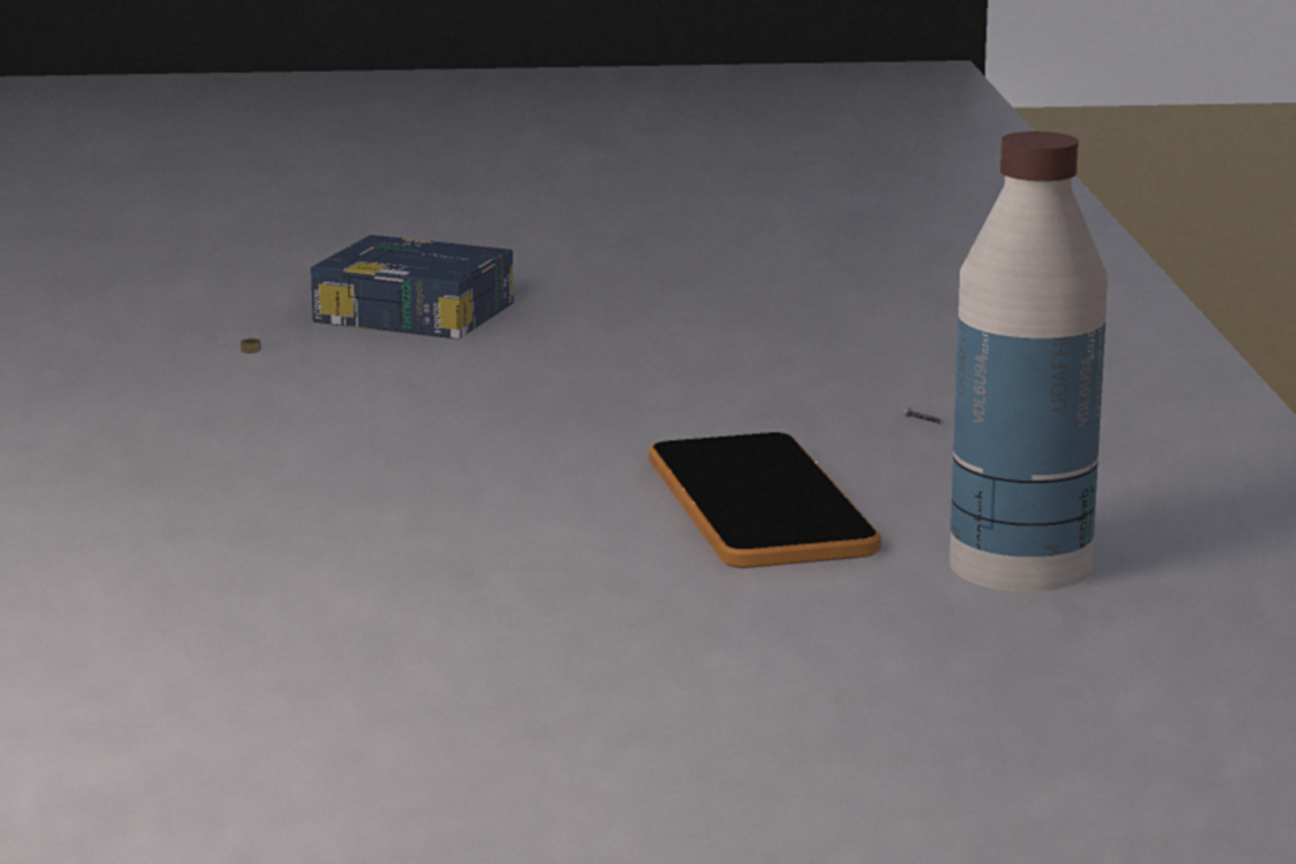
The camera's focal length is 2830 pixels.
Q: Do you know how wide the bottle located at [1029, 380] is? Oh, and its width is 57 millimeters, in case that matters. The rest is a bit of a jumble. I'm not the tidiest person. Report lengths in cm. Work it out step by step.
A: Physical size ≈ 5.7 cm (given)
There's nothing to calculate: the width is 5.7 cm.
